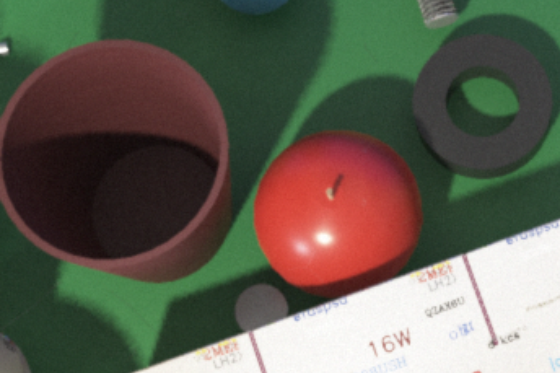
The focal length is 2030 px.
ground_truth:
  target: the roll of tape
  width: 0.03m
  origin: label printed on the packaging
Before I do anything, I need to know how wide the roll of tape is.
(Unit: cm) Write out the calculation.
True size = 3.0 cm (your figure)
Answer: 3.0 cm
